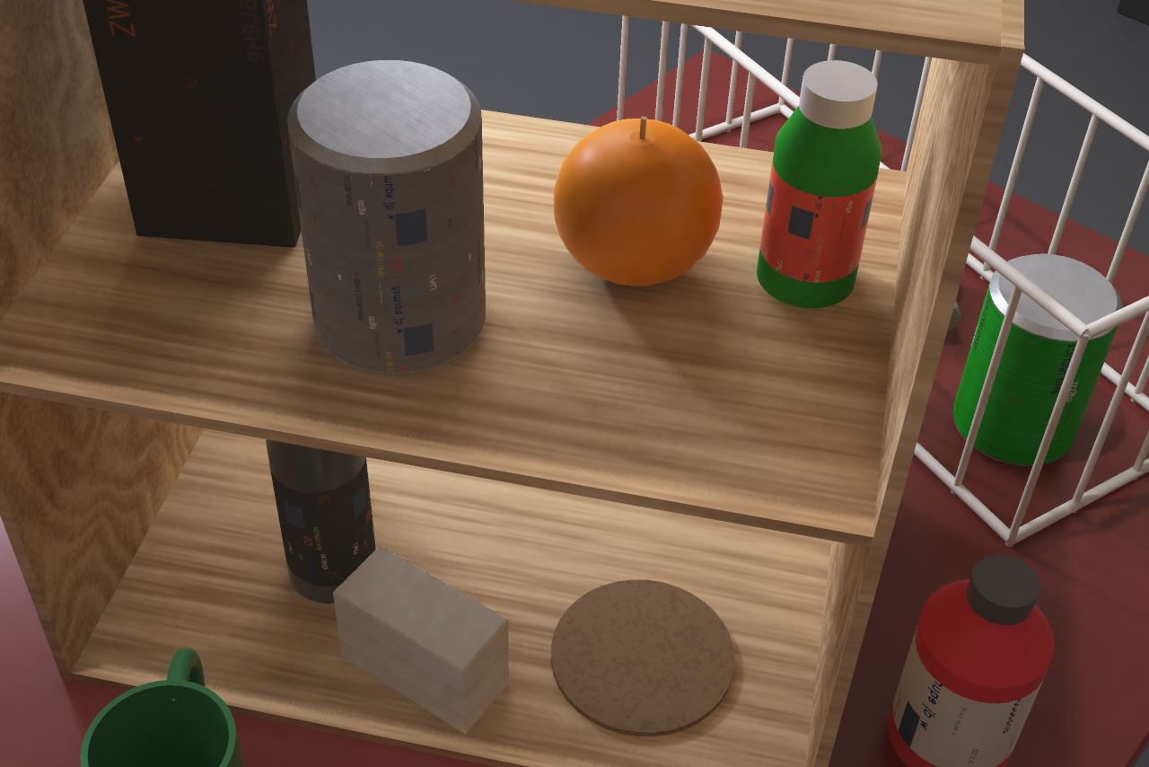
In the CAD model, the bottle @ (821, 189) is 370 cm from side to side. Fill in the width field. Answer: That 370 cm doesn't fit this picture. I'd estimate 4.3 cm.
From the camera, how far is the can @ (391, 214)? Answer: 55.5 cm.
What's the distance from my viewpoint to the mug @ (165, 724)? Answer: 69.2 cm.
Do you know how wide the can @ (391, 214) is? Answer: 7.1 cm.
